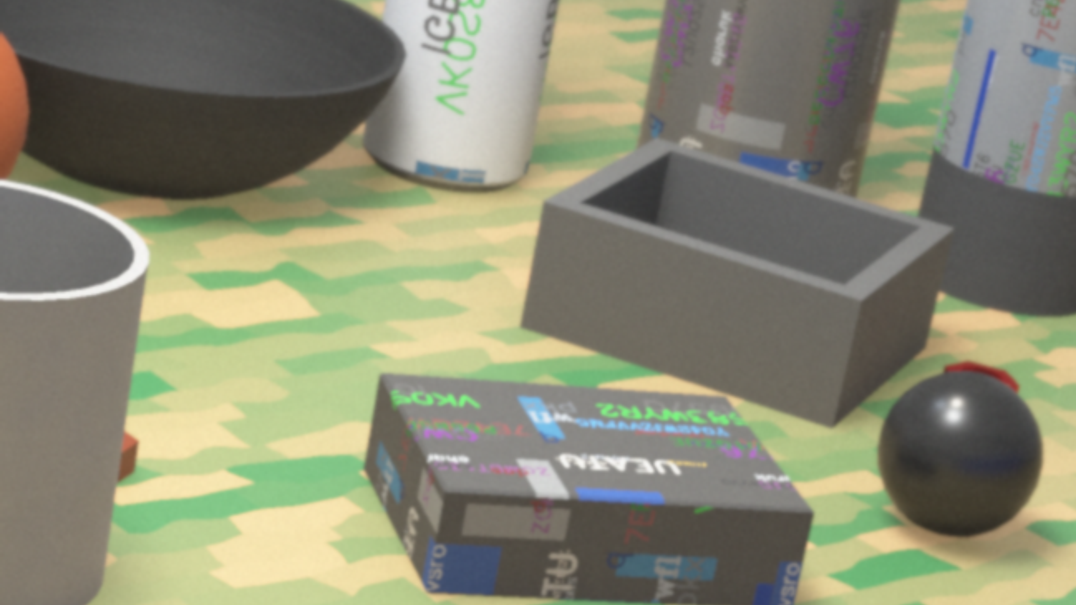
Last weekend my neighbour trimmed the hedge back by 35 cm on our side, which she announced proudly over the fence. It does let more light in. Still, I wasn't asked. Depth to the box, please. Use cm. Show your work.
True size ≈ 11.1 cm
Endpoints: (369, 480), (812, 510)
Size in the image = √((812 - 369)² + (510 - 480)²) = 444 px
Focal length ≈ 3470 px
Depth = focal length × true size / size in the image = 3470 × 11.1 / 444 = 86.8 cm
